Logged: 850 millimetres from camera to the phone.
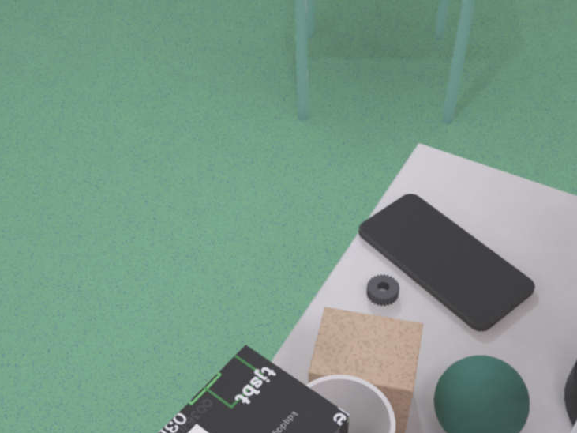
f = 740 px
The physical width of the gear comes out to 36 millimetres.
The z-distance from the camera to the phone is 850 millimetres.
